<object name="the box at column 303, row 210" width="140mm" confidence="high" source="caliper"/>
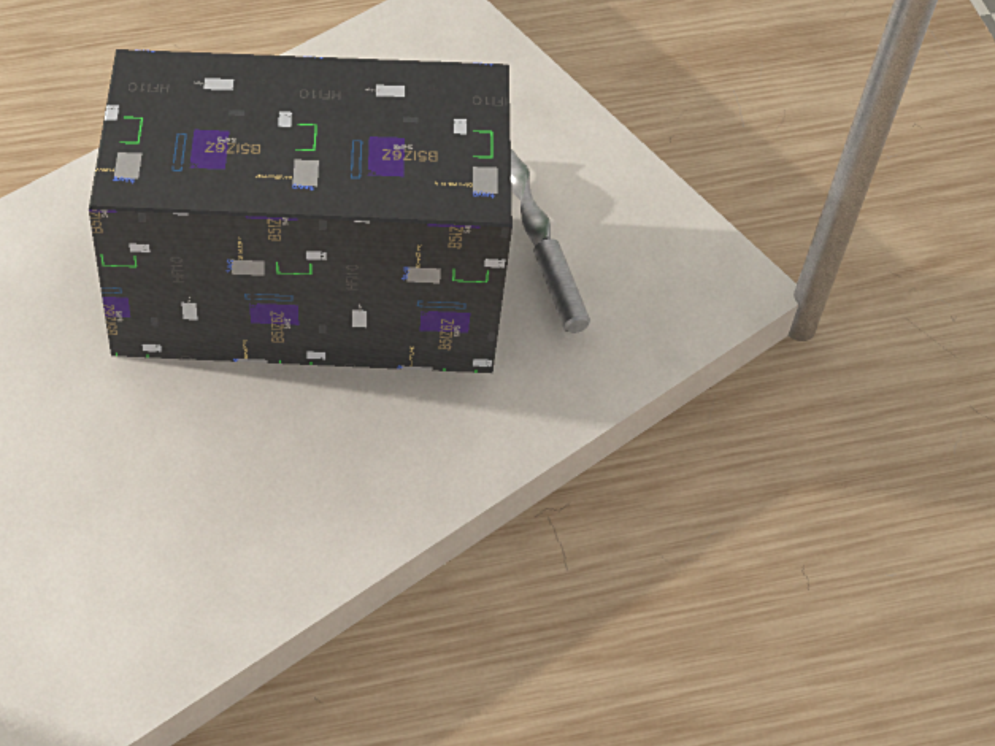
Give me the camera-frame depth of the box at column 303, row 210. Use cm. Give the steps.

Actual span = 14.0 cm (from the question)
Opposite edges: (89, 202), (511, 219)
Span in pixels = √((511 - 89)² + (219 - 202)²) = 422 px
Focal length ≈ 1810 px
Depth = focal length · actual span / span in pixels = 1810 · 14.0 / 422 = 60.0 cm
